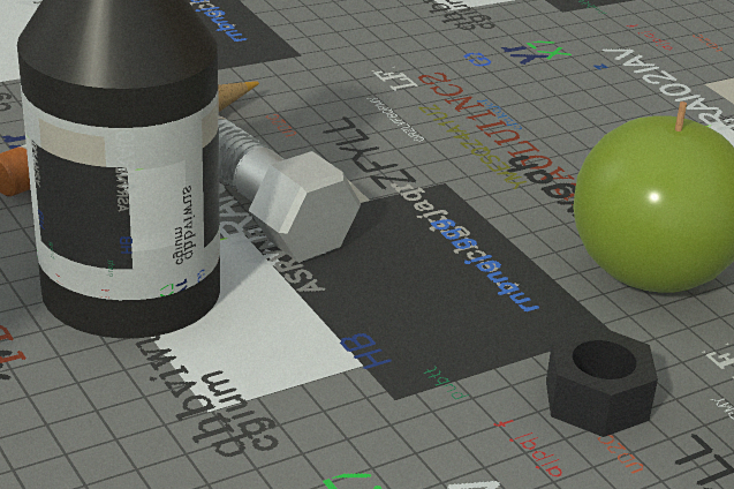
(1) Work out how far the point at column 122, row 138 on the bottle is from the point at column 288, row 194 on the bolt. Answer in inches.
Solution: Straight line: 3.2 inches.
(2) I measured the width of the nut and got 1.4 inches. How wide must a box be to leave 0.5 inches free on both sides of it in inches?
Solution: It works out to 2.4 inches.
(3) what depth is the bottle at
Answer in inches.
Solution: 17.5 inches.
